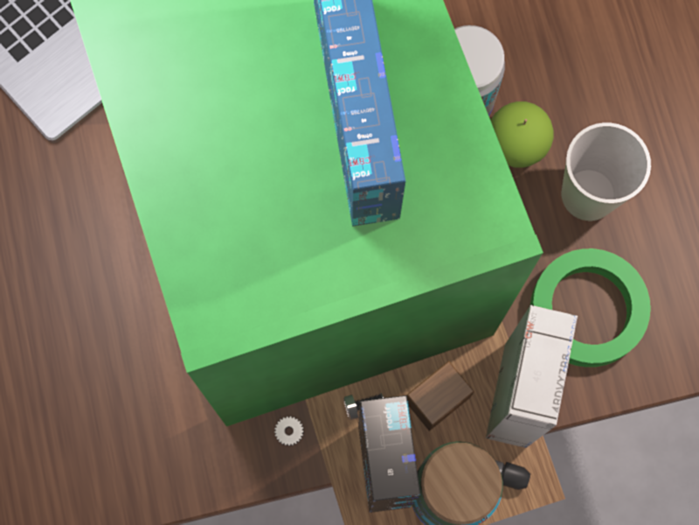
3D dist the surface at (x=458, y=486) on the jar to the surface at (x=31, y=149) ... 0.547 m
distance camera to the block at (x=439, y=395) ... 1.162 m
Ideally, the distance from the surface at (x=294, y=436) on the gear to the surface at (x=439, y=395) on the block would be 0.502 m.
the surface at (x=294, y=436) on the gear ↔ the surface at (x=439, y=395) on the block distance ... 0.142 m
